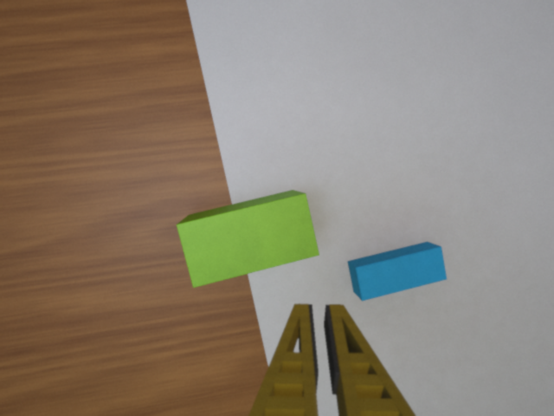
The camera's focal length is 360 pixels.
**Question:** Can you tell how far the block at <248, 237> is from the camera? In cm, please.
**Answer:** ~23 cm.

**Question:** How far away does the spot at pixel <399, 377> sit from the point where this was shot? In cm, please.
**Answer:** ~31.3 cm.

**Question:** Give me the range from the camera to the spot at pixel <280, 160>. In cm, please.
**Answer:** ~28.5 cm.

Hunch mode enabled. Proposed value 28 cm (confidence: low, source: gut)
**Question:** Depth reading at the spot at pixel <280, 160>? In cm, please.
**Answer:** ~28.5 cm.

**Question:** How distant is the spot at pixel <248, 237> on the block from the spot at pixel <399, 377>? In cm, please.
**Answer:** ~19.9 cm.

